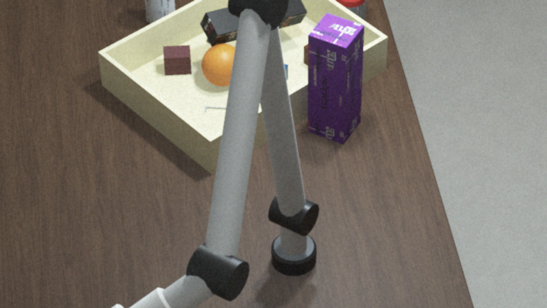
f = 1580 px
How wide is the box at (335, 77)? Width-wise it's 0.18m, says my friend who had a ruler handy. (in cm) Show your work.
Actual size = 18.0 cm (as stated)
Answer: 18.0 cm
